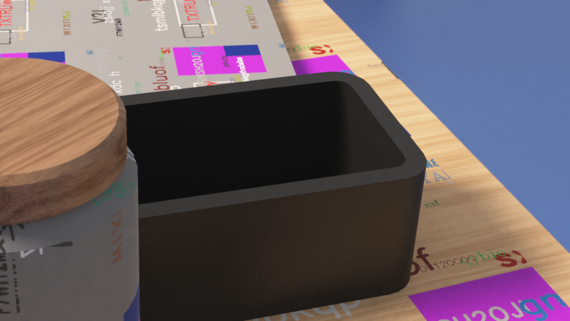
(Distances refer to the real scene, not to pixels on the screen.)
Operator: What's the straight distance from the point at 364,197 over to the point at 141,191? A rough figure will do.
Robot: 11 centimeters
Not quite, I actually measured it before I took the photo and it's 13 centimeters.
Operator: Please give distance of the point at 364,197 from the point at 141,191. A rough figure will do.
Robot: 13 centimeters
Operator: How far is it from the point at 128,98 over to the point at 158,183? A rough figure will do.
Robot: 5 centimeters
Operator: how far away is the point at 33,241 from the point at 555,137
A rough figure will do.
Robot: 242 centimeters
